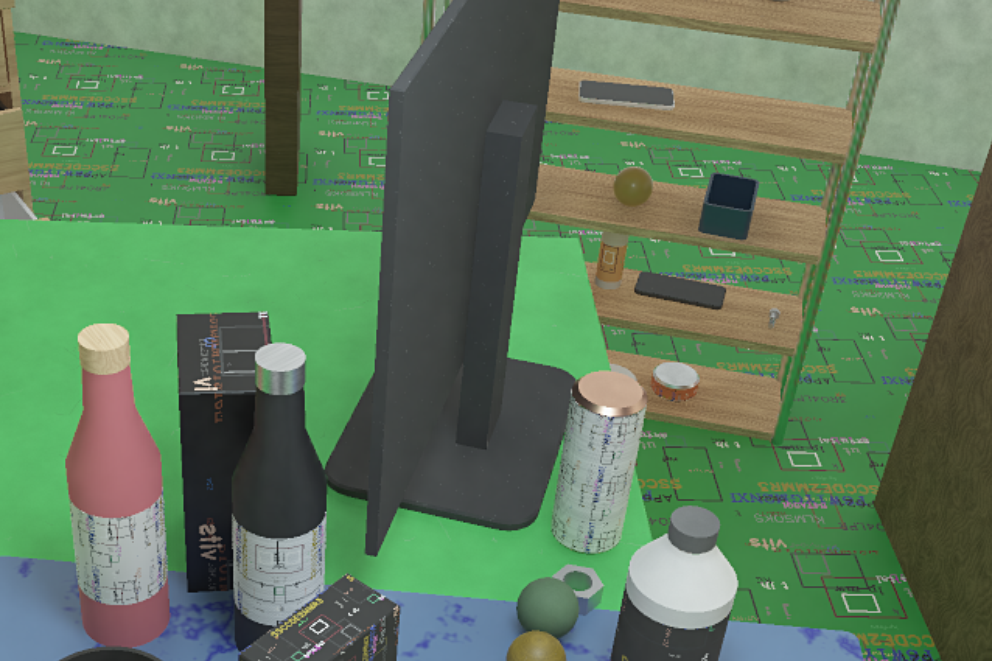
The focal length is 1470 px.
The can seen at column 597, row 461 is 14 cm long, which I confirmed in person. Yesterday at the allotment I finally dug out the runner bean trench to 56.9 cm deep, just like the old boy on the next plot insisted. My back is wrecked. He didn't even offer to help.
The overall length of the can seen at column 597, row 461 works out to 14 cm.
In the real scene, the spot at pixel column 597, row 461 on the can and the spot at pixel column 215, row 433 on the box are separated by 27.4 cm, point to point.
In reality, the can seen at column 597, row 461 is 5.2 cm wide.
